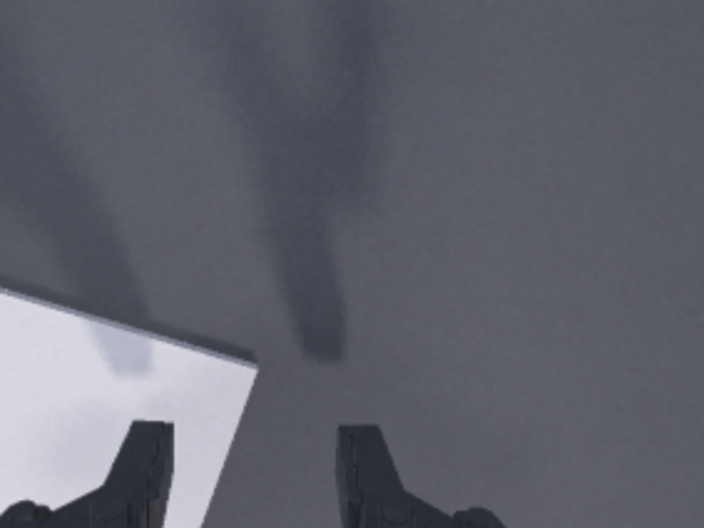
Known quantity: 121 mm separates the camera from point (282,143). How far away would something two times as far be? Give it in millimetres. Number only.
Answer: 242
